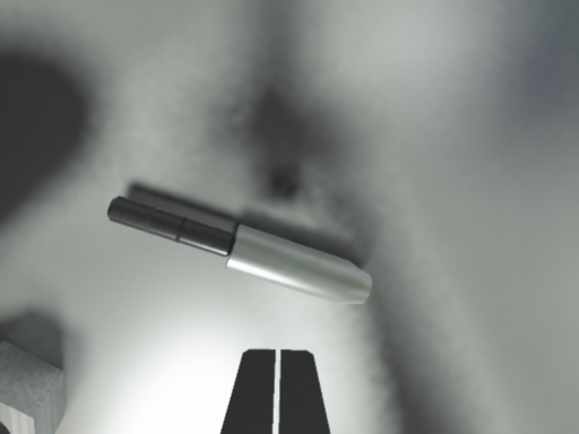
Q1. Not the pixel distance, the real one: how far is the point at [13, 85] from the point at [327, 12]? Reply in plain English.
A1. Around 7.1 cm, point to point.

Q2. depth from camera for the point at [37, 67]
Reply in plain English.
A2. 9.1 cm, roughly.

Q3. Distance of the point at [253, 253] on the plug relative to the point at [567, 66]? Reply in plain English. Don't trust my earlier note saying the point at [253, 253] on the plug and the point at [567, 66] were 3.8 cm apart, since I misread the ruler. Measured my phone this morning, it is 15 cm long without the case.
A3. Just about 8.3 cm.

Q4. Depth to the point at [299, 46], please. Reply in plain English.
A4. Maybe 9.1 cm.

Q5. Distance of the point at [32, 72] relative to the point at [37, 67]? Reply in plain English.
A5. It comes to 0.2 cm.

